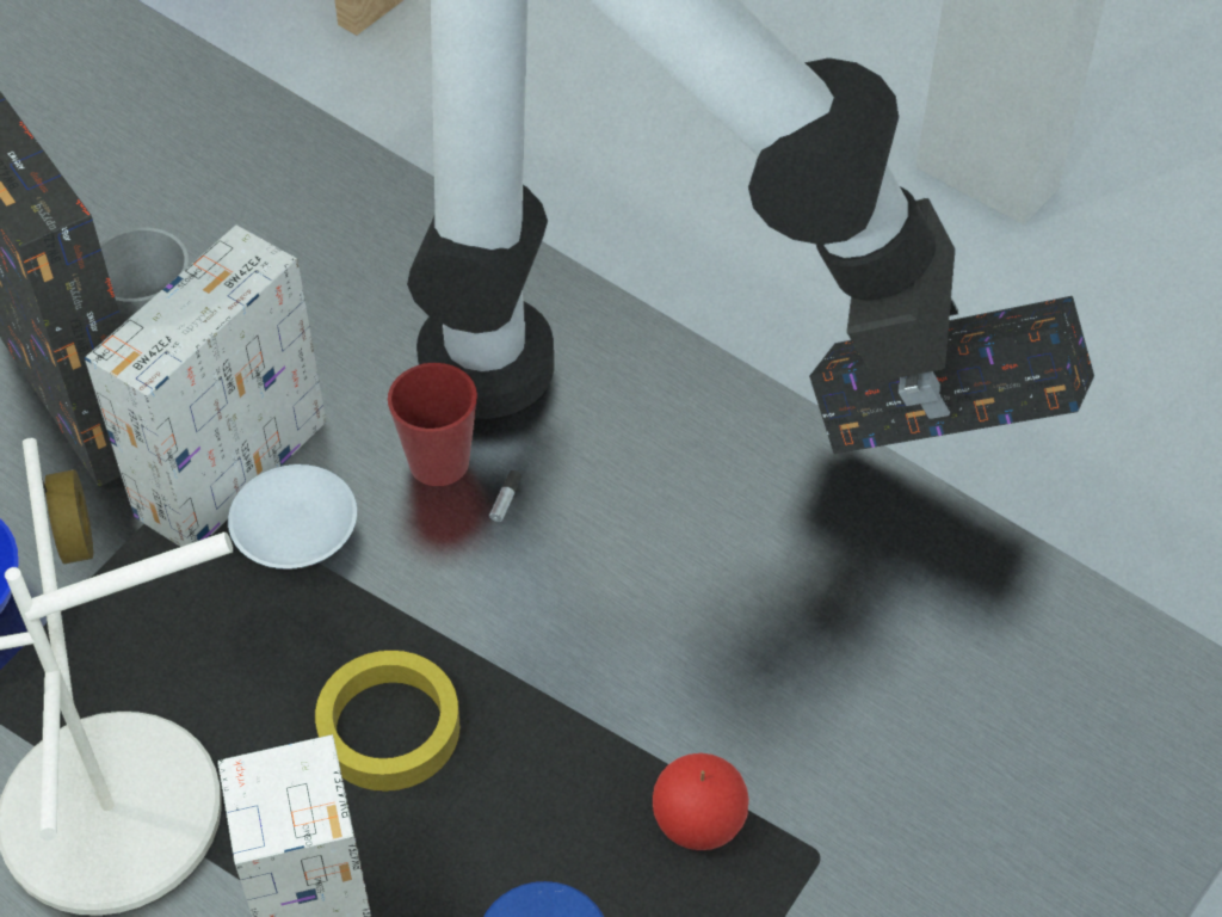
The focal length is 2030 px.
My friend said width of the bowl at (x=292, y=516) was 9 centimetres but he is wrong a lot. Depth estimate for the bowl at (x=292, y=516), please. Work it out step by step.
Physical size ≈ 9.5 cm
Edge pixels: (229, 516), (356, 516)
Size in pixels = 356 − 229 = 127 px
Distance from the camera = focal length × physical size / size in pixels = 2030 × 9.5 / 127 = 151.9 cm
